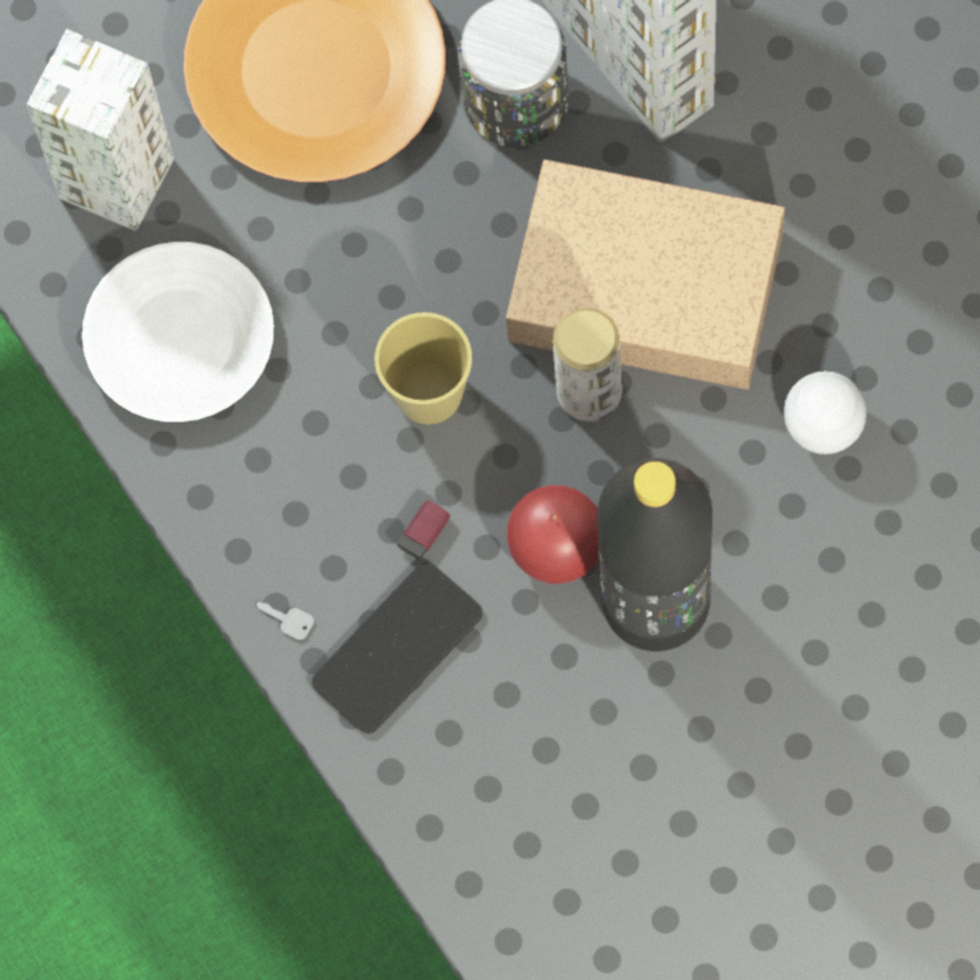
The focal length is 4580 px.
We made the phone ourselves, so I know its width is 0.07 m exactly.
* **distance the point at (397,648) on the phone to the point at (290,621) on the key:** 0.09 m
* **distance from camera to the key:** 3.78 m
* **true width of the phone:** 0.07 m
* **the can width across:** 0.05 m
